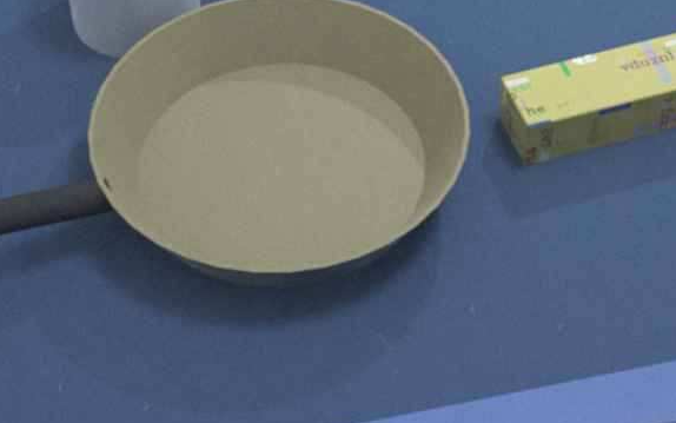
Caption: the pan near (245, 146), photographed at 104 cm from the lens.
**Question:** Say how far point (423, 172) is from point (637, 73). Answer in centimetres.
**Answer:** 13.6 cm

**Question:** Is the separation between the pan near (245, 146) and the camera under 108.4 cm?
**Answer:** Yes.

